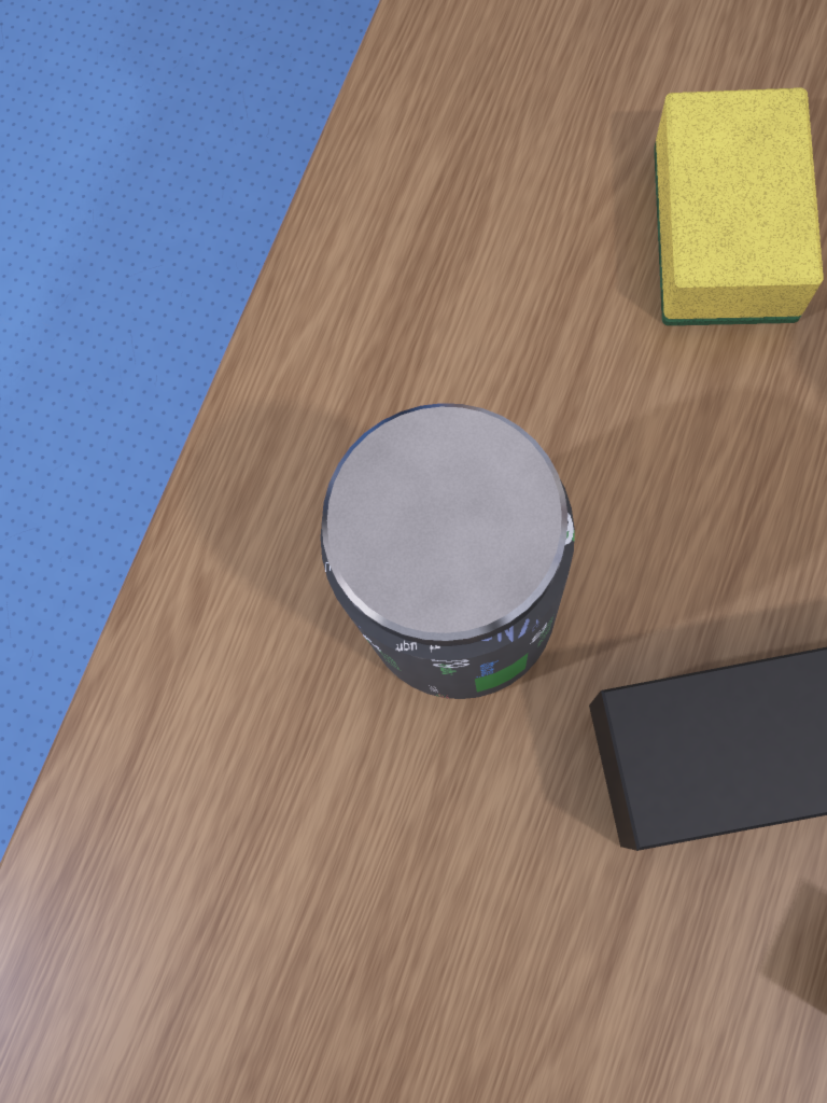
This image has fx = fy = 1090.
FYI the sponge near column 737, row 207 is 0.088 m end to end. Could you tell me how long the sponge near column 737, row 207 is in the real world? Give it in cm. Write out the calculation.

Real span = 8.8 cm (as stated)
So the length is 8.8 cm.
